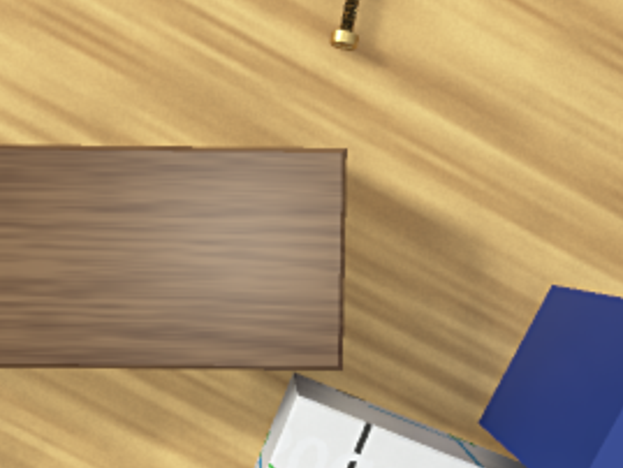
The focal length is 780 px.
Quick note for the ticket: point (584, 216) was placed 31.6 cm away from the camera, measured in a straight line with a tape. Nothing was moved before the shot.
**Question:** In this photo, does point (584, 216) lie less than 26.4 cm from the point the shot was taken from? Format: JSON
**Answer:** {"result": false}

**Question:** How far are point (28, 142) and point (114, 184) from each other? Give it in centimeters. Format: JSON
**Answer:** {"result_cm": 6.4}

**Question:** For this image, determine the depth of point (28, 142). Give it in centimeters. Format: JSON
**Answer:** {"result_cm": 30.4}

